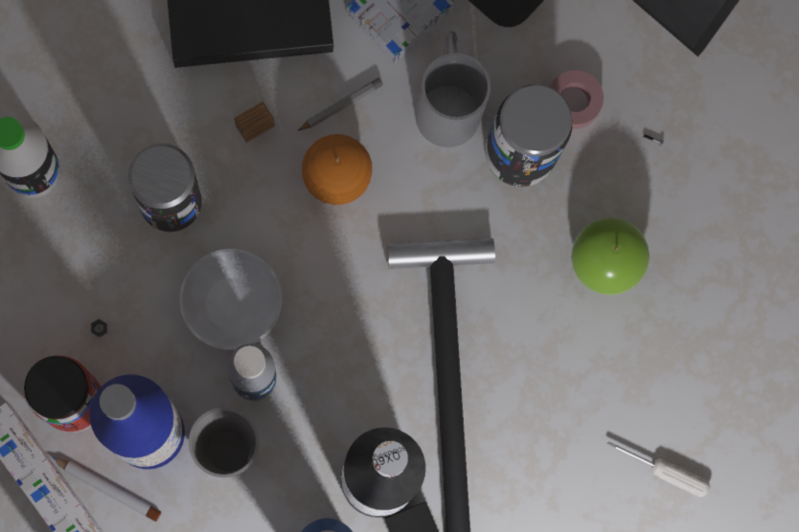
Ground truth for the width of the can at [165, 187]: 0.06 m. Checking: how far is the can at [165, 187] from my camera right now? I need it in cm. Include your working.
Physical size = 6.0 cm, as given
Opposite edges: (134, 198), (195, 177)
Apparent size = √((195 - 134)² + (198 - 177)²) = 65 px
Focal length ≈ 1780 px
Depth = focal length · physical size / apparent size = 1780 · 6.0 / 65 = 164.3 cm
